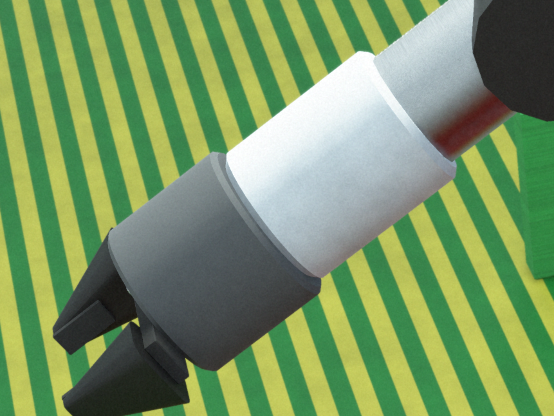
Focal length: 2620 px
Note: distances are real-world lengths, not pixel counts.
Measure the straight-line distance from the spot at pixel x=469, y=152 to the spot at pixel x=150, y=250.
Estimated: 195.9cm.
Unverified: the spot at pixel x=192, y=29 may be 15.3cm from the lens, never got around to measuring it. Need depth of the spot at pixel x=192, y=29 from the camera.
I'd estimate 330.2cm.
